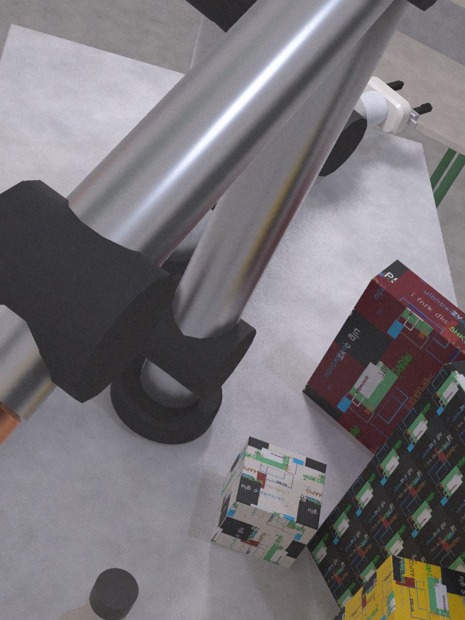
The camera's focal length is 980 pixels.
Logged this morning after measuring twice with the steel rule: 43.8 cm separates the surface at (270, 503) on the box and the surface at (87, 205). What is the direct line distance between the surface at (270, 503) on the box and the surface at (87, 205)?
Based on your figure, 43.8 cm.

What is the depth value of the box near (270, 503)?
That's 88.5 cm.

